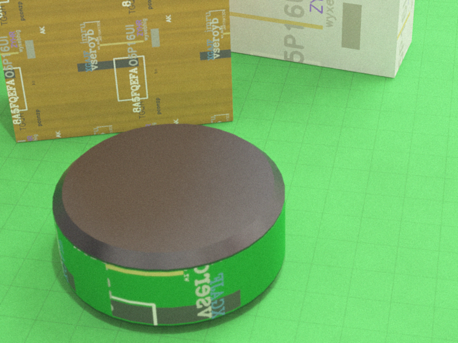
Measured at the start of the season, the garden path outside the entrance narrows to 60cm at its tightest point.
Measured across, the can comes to 8.2cm.
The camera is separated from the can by 37.3cm.
